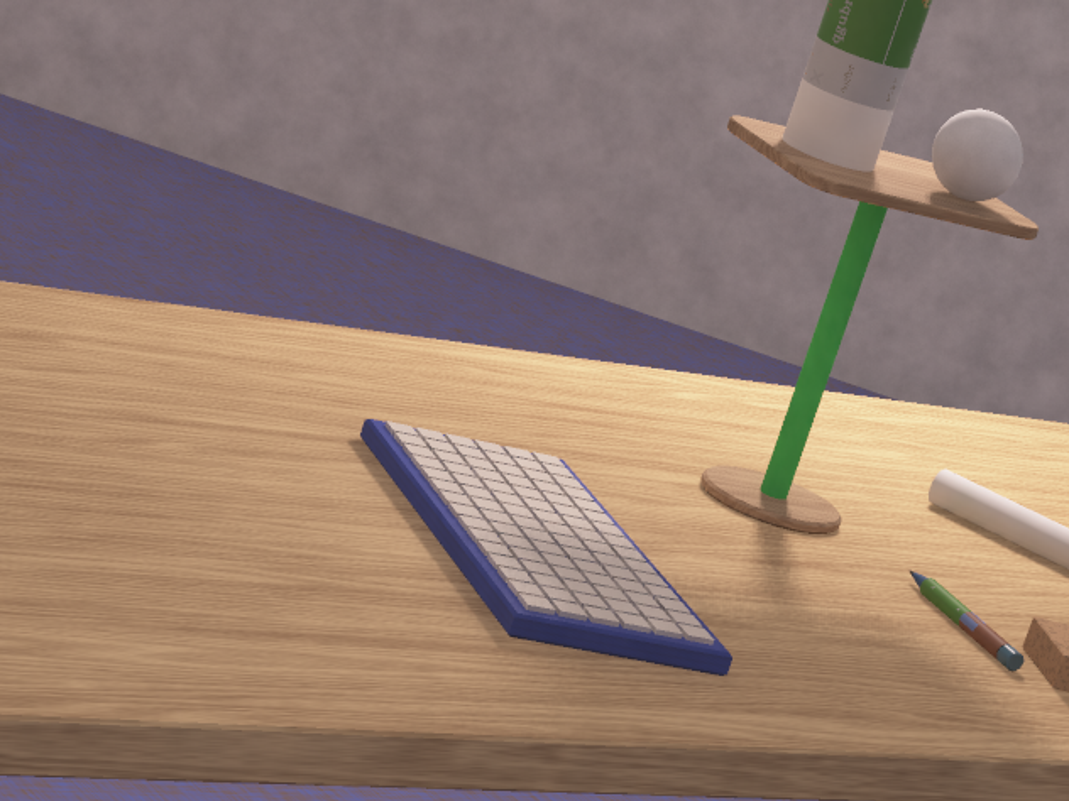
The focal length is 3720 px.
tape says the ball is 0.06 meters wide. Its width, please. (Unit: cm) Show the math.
Physical span = 6.0 cm (from the question)
Answer: 6.0 cm
